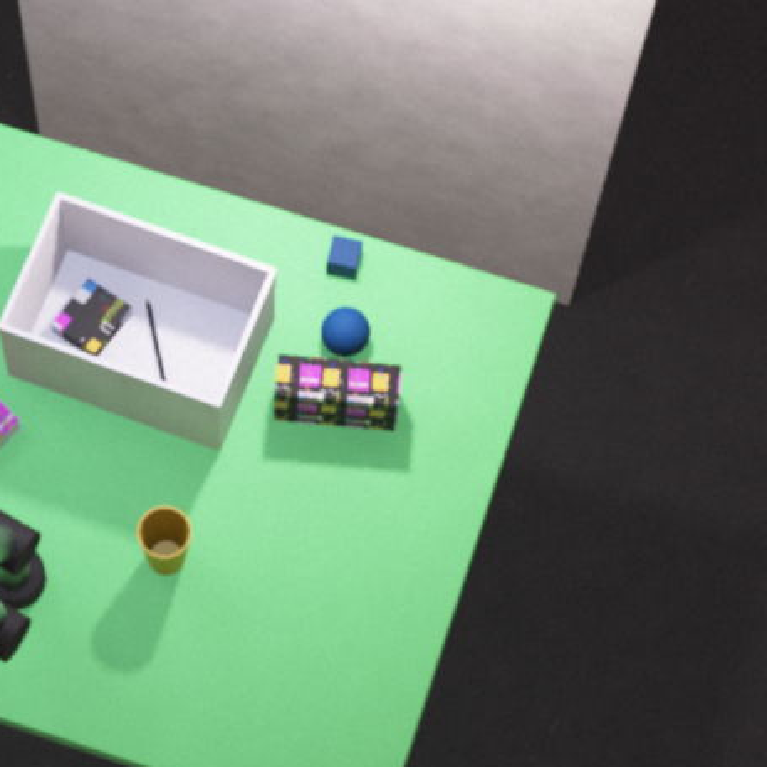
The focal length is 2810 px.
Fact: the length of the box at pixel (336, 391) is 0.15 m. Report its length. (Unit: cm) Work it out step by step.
Real size = 15.0 cm (your figure)
So the length is 15.0 cm.
